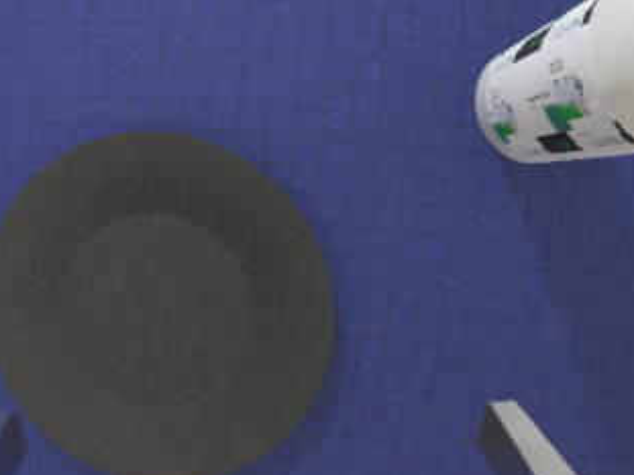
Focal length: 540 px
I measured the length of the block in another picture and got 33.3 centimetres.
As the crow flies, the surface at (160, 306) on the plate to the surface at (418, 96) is 16.3 centimetres.
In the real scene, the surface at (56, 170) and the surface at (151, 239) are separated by 5.7 centimetres, point to point.
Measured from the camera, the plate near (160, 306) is 25.3 centimetres away.
